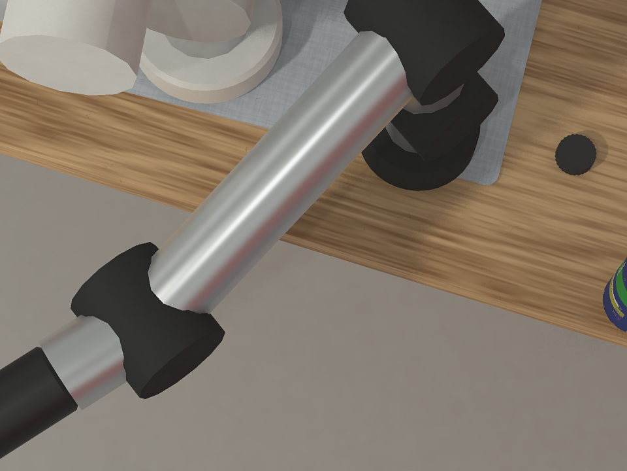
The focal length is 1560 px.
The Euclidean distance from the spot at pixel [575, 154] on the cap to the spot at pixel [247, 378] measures 0.86 meters.
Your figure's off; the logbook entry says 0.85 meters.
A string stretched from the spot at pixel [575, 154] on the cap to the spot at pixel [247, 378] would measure 0.85 meters.
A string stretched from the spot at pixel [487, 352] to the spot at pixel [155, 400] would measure 0.43 meters.
